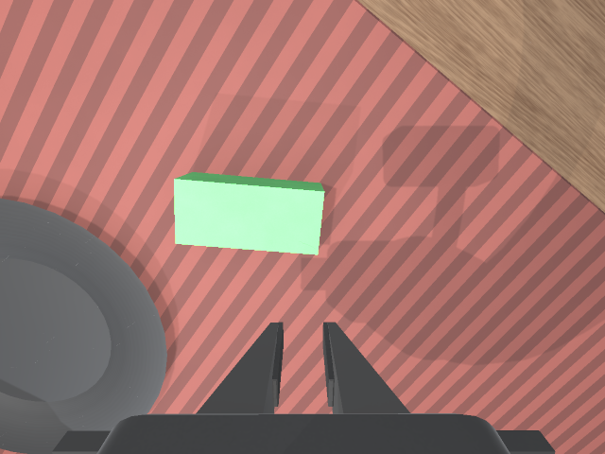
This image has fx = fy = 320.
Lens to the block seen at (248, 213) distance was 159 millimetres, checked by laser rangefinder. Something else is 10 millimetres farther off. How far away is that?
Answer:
Going by the figure you gave, it's 169 millimetres.
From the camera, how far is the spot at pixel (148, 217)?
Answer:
The camera is separated from the spot at pixel (148, 217) by 188 millimetres.
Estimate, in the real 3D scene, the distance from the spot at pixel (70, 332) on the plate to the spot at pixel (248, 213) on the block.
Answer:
Straight-line distance, the spot at pixel (70, 332) on the plate to the spot at pixel (248, 213) on the block: 149 millimetres.
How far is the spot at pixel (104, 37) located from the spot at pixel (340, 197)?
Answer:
The vector from the spot at pixel (104, 37) to the spot at pixel (340, 197) has a length of 146 millimetres.
